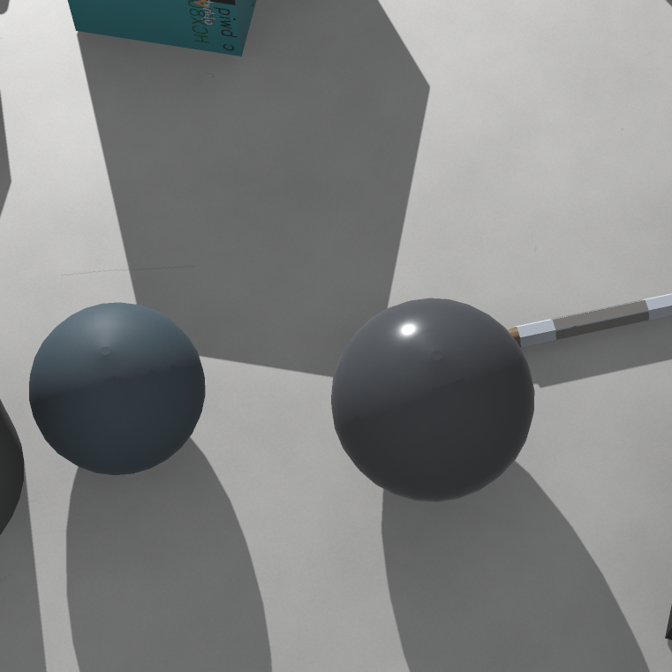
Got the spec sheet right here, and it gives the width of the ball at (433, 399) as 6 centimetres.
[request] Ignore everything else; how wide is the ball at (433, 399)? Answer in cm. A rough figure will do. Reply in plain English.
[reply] In reality, the ball at (433, 399) is 6 centimetres wide.
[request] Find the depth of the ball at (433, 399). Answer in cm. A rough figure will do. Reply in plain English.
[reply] The ball at (433, 399) is at a depth of 45 centimetres.
